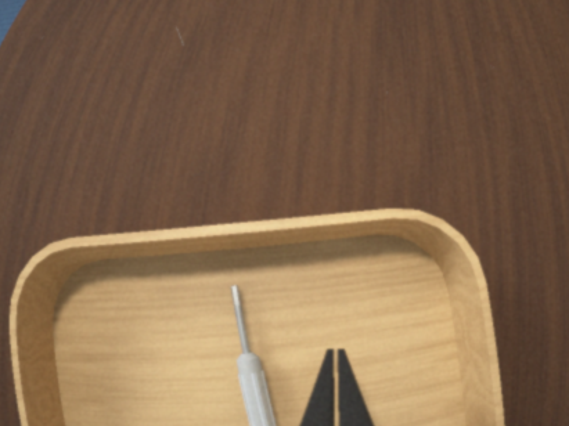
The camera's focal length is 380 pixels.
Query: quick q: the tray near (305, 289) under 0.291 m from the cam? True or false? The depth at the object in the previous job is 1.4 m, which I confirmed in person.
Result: True
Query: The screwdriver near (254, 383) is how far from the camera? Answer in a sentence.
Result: The range from the camera to the screwdriver near (254, 383) is 0.171 m.
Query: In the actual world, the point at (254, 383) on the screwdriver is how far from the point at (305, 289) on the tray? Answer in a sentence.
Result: The segment joining the point at (254, 383) on the screwdriver and the point at (305, 289) on the tray has a length of 0.056 m.
